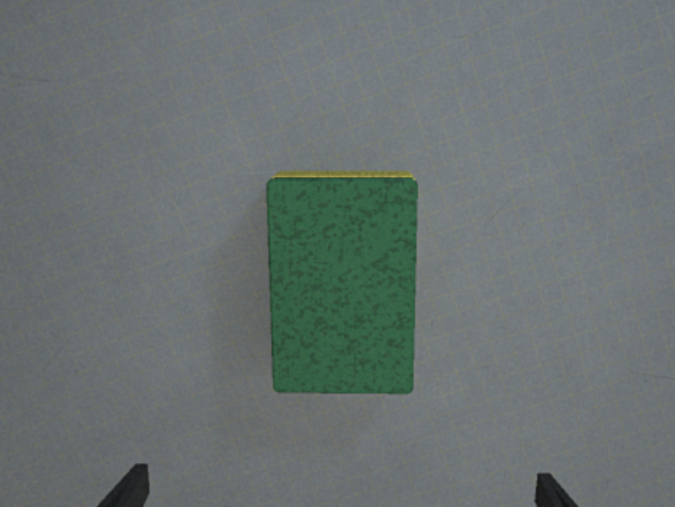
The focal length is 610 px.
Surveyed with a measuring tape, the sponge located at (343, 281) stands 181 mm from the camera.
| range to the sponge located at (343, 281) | 181 mm |
